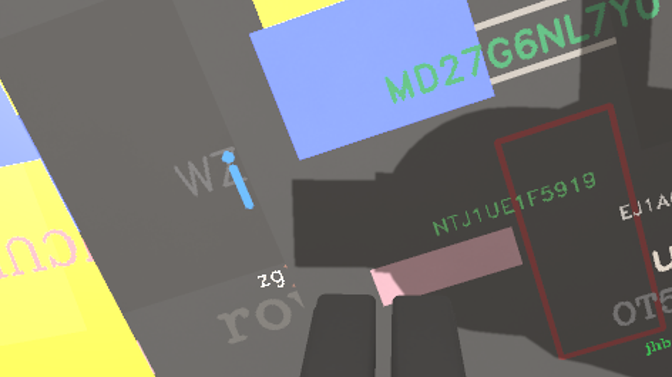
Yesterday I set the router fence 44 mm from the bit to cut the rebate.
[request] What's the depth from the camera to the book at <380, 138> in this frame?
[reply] about 159 mm
